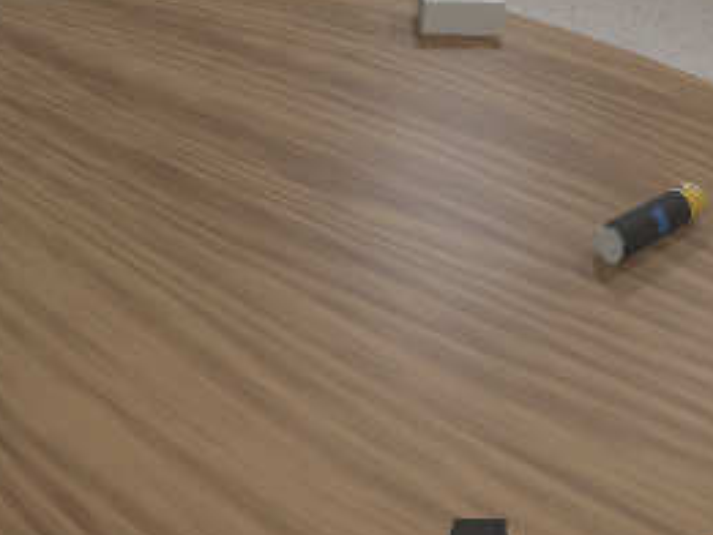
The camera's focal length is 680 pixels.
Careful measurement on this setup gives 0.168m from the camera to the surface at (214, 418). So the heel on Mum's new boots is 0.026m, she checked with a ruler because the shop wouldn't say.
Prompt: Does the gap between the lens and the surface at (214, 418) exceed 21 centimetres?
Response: no

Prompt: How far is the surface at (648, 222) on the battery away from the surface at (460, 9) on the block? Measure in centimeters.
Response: 17.7 centimetres

